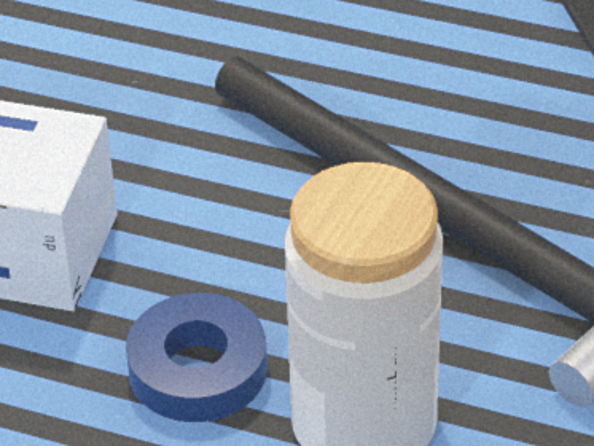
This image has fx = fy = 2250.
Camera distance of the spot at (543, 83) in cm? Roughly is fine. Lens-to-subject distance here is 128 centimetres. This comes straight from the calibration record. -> 128 centimetres
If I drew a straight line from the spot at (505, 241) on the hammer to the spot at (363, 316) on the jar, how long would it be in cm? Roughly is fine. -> 18 centimetres
